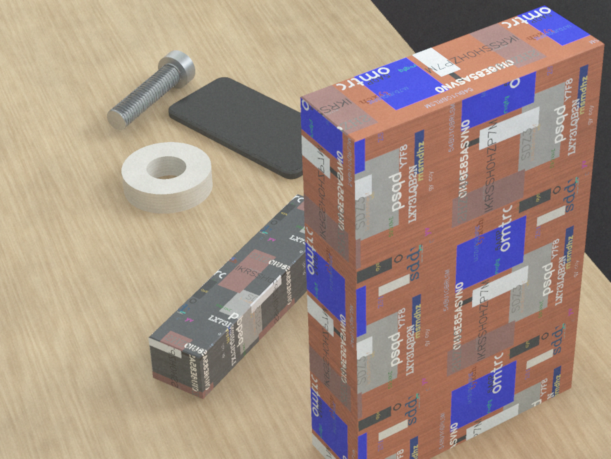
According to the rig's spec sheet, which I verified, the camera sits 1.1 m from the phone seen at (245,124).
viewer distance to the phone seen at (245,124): 1.1 m
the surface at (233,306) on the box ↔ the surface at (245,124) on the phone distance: 0.22 m
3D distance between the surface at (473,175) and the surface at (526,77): 0.05 m
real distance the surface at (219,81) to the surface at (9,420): 0.34 m
